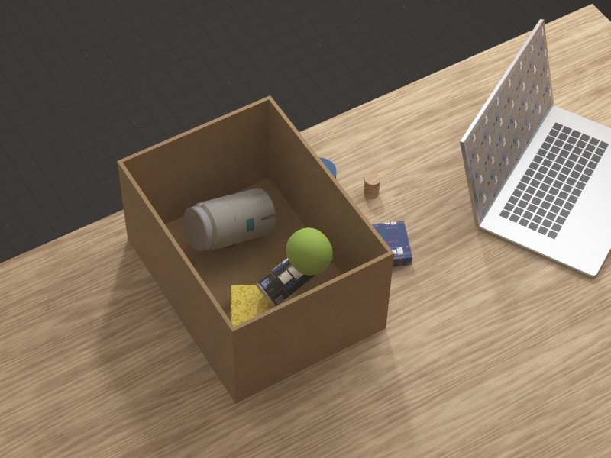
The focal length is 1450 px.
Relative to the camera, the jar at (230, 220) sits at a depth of 2.5m.
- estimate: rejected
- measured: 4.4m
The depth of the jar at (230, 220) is 4.4m.
